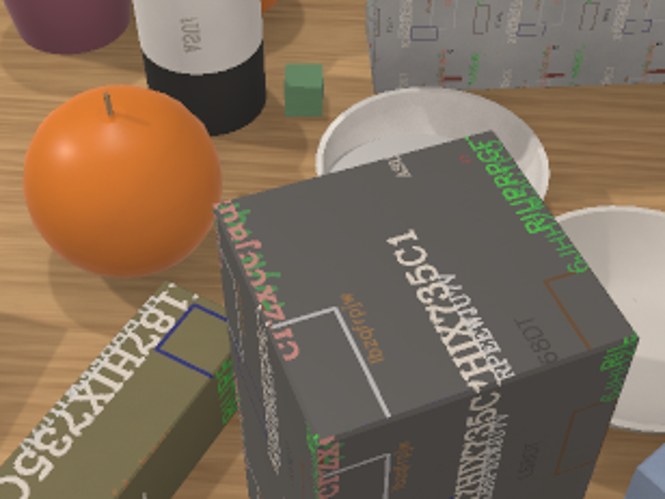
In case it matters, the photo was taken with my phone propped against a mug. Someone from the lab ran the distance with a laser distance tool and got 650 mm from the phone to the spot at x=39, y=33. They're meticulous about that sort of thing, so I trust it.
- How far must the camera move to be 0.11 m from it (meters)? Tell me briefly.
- That comes to 0.54 m.
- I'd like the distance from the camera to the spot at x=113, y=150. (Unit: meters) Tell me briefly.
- The range from the camera to the spot at x=113, y=150 is 0.485 m.
